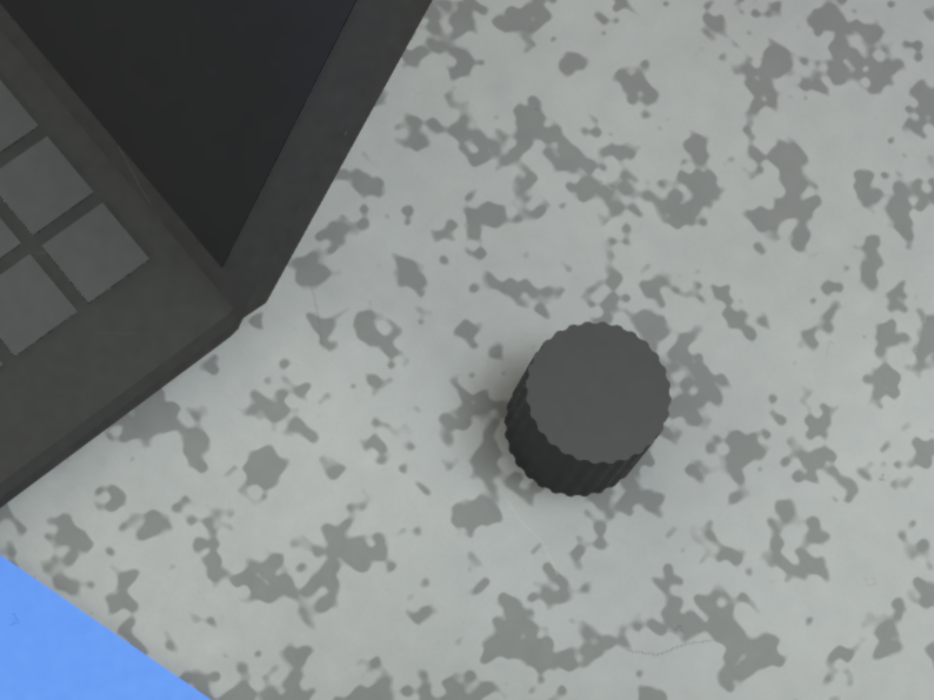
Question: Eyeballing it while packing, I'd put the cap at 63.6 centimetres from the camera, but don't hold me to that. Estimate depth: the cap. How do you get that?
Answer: True size ≈ 3.0 cm
Edges: (529, 366), (644, 452)
Size in pixels = √((644 - 529)² + (452 - 366)²) = 144 px
Focal length ≈ 2500 px
Distance = focal length × true size / size in pixels = 2500 × 3.0 / 144 = 52.1 cm
